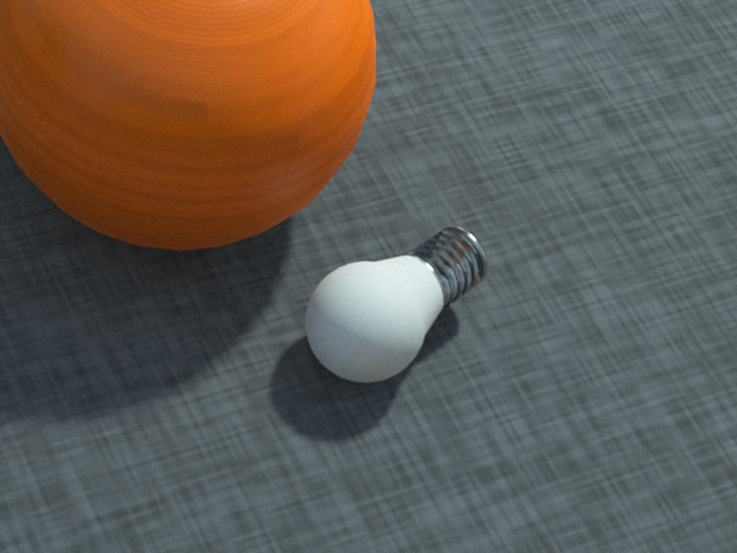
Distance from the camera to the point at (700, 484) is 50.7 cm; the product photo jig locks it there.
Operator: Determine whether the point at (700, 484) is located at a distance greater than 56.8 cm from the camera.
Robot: no
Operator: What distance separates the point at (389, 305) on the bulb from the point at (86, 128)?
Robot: 7.3 cm
